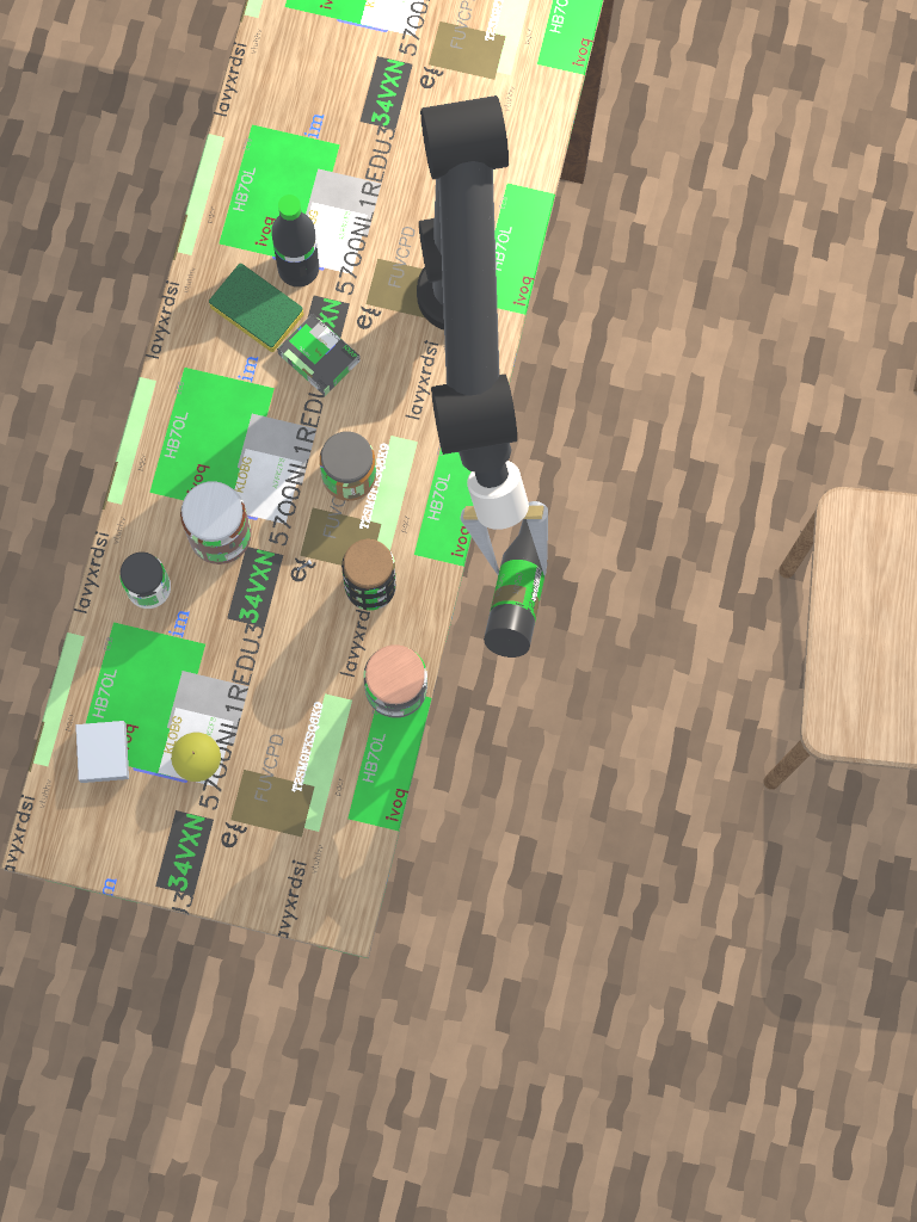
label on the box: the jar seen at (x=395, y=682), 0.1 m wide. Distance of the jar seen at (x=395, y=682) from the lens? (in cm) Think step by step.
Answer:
Real span = 10.0 cm (as stated)
Edge pixels: (364, 681), (426, 681)
Apparent span = 426 - 364 = 62 px
Focal length ≈ 2340 px
Distance = focal length × real span / apparent span = 2340 × 10.0 / 62 = 377.4 cm
